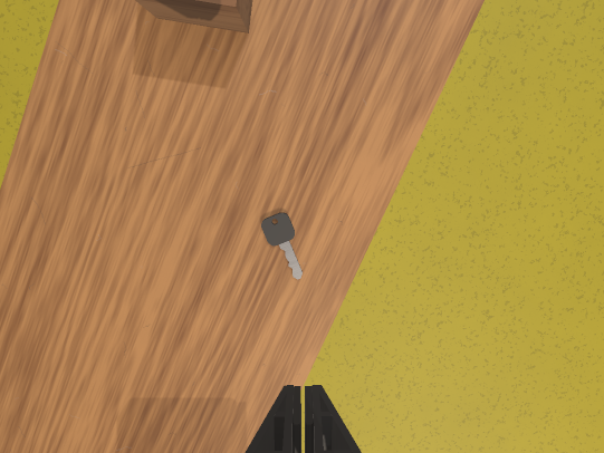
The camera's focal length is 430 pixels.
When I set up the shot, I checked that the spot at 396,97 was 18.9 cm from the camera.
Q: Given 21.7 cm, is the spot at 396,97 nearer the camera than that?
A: yes
